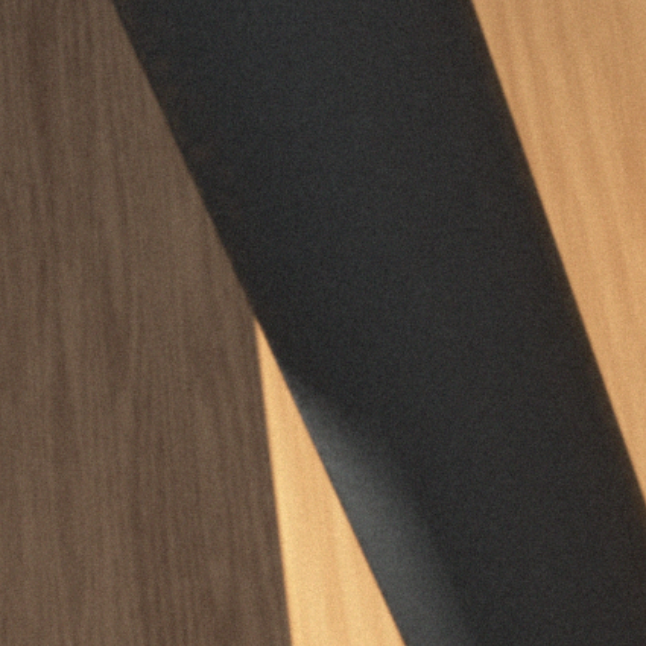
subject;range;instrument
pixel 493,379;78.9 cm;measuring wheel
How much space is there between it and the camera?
78.9 cm.

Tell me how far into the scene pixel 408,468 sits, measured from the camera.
80.7 cm.

